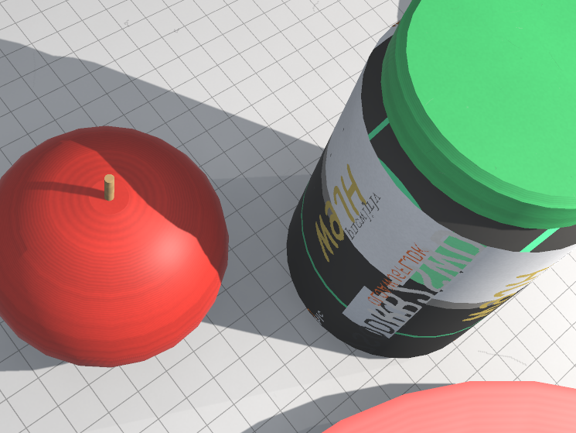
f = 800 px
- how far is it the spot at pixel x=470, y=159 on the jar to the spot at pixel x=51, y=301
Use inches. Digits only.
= 4.4
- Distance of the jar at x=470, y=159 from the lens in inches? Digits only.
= 6.9
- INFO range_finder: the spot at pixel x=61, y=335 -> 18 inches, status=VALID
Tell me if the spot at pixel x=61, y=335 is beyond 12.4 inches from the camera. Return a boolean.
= True
